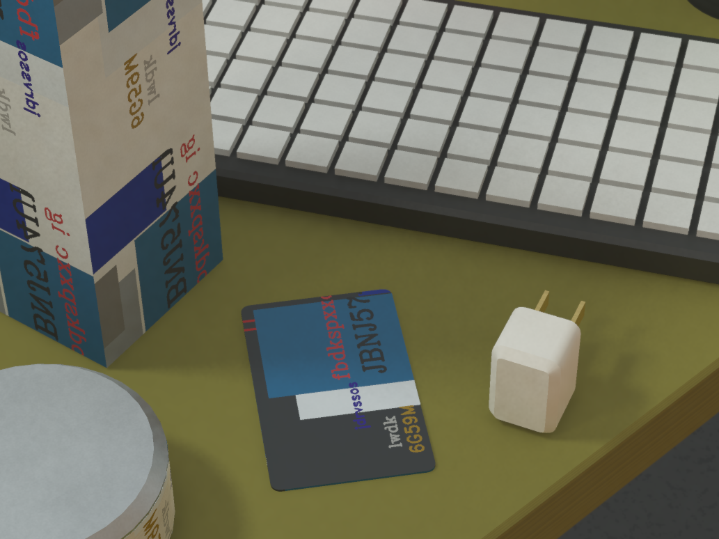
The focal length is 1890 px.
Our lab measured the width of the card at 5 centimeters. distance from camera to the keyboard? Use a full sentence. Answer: The keyboard is at a depth of 66 centimeters.
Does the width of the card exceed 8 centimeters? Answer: No
